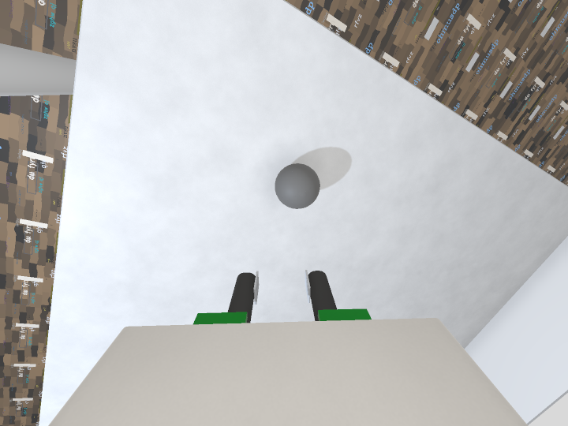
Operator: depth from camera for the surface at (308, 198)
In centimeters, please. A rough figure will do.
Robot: roughly 34 cm
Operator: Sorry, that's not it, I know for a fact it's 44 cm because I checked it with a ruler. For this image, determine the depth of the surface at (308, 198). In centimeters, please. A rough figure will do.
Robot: 44 cm
